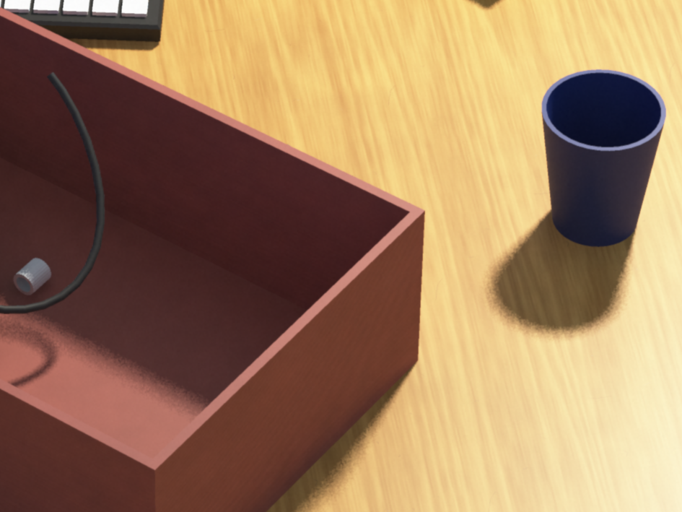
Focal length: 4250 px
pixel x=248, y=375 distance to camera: 235 centimetres
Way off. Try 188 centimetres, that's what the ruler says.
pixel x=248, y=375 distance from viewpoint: 188 centimetres
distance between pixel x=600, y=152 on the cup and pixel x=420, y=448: 17 centimetres
